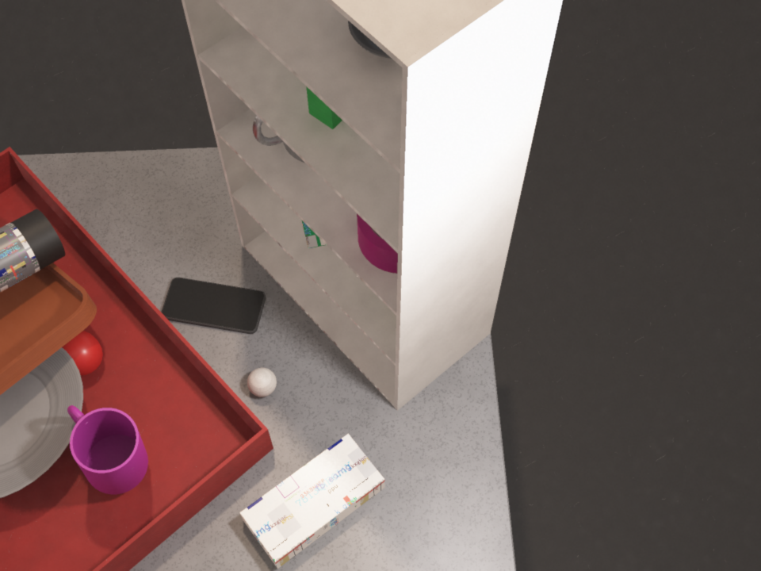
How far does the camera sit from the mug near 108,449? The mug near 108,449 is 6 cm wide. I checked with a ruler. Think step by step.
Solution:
Physical size ≈ 6.0 cm (your figure)
Edges: (72, 451), (144, 446)
Apparent size = √((144 − 72)² + (451 − 446)²) = 72 px
Focal length ≈ 1010 px
Distance = focal length × physical size ÷ apparent size = 1010 × 6.0 ÷ 72 = 84.2 cm
